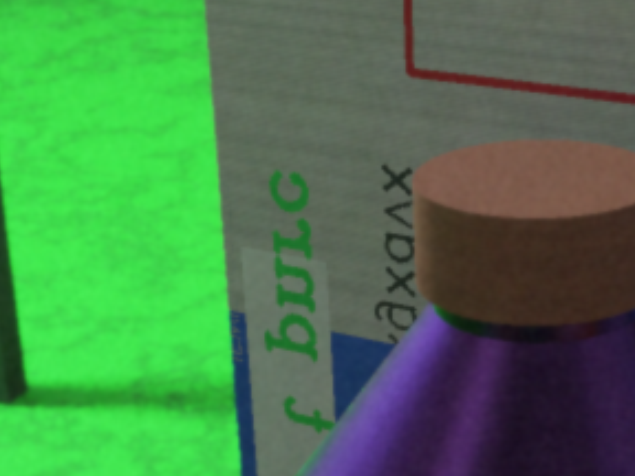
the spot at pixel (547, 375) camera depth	20.2 cm
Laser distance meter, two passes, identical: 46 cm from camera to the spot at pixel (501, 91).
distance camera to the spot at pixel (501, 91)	46 cm
